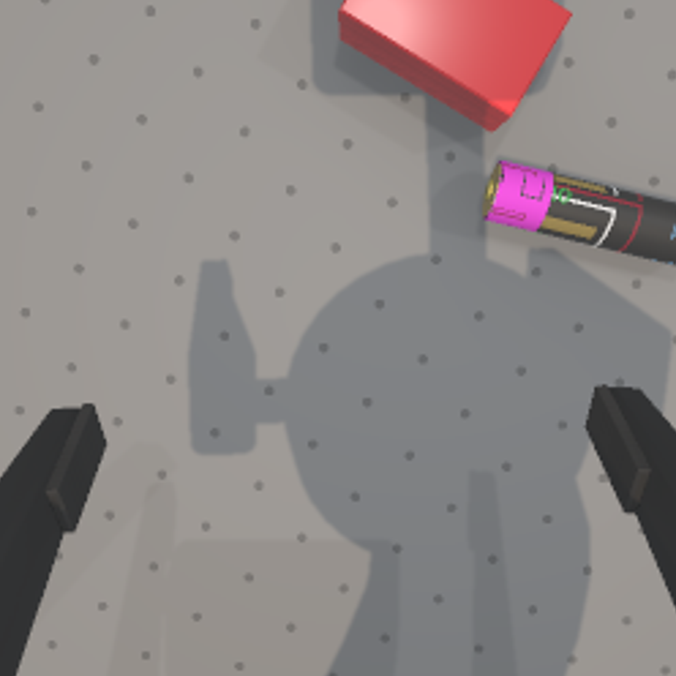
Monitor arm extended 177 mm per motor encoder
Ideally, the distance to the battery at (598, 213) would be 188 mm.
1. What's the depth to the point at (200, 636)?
230 mm
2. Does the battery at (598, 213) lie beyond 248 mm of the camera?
no
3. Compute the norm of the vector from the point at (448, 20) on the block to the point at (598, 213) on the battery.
70 mm
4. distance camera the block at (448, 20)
182 mm
